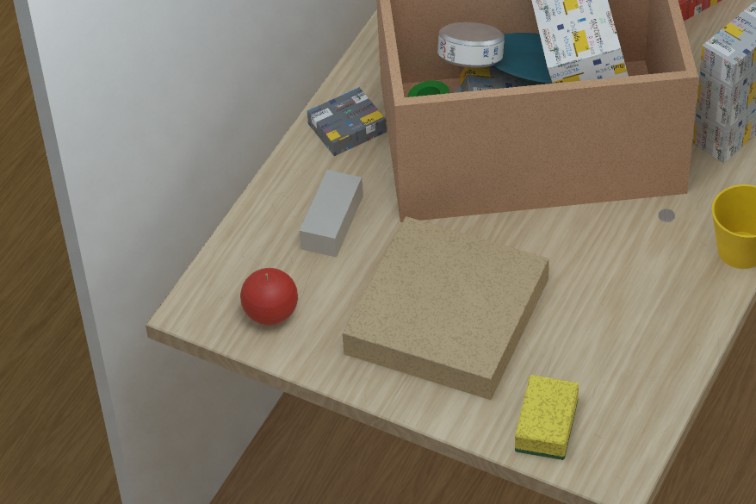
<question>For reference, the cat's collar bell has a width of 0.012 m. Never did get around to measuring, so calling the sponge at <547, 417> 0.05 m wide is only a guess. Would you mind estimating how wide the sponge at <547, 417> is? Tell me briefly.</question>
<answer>The physical width of the sponge at <547, 417> comes out to 0.06 m.</answer>
